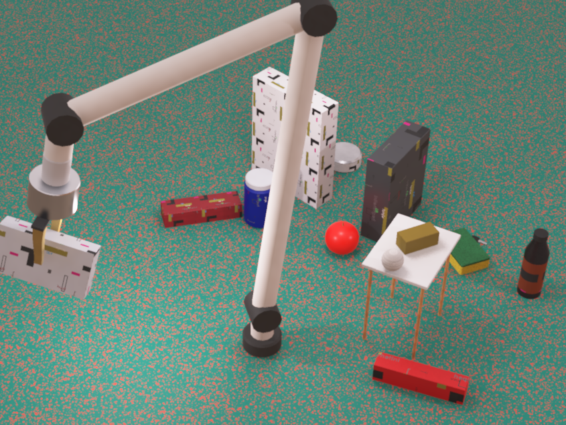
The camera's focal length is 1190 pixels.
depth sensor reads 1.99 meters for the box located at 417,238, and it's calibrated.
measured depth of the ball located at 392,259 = 1.94 meters.
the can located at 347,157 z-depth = 2.46 meters.
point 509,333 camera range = 2.12 meters.
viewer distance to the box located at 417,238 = 1.99 meters.
